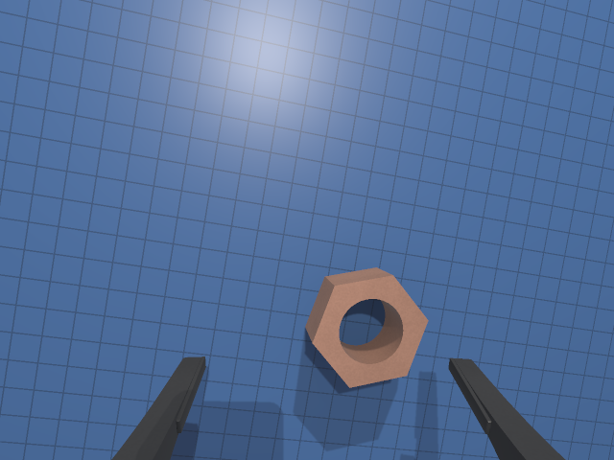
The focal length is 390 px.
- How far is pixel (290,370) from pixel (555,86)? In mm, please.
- The distance is about 167 millimeters.
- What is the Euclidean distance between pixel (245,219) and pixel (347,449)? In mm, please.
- Around 107 millimeters.
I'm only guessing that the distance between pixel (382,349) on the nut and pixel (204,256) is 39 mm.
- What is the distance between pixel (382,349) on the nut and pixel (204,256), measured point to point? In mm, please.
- Somewhere around 79 millimeters.
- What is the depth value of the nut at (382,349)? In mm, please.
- Roughly 155 millimeters.
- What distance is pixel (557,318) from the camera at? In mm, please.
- That's 178 millimeters.
